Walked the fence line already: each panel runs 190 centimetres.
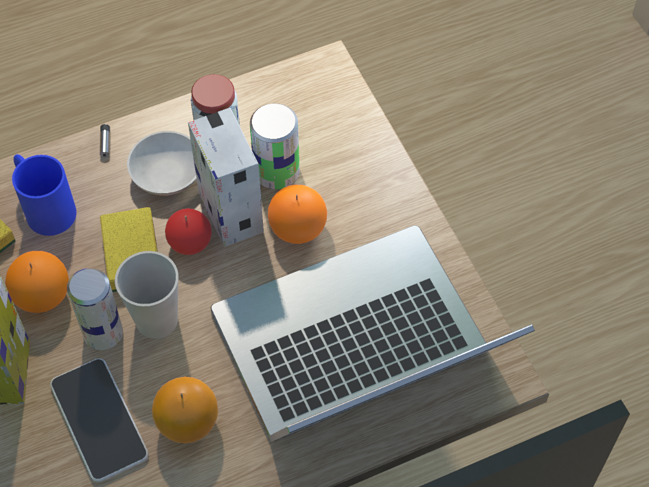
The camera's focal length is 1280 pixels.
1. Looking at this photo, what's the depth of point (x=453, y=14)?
Approx. 286 centimetres
